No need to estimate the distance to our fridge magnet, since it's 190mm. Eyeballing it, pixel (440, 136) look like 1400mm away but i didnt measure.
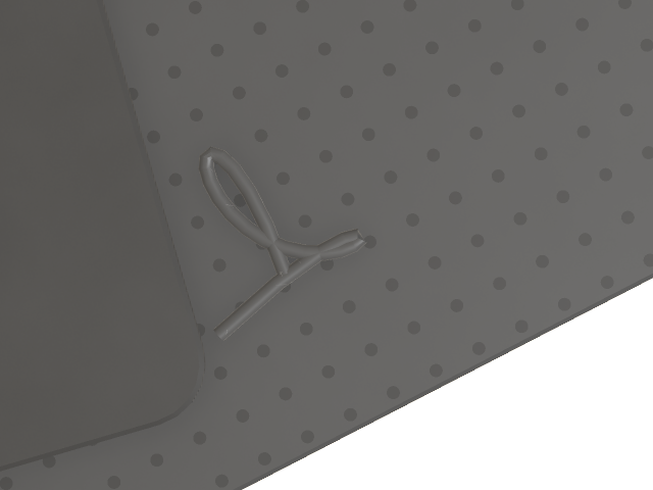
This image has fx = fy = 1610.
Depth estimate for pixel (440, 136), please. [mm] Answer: 662
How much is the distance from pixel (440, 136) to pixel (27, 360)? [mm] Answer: 191
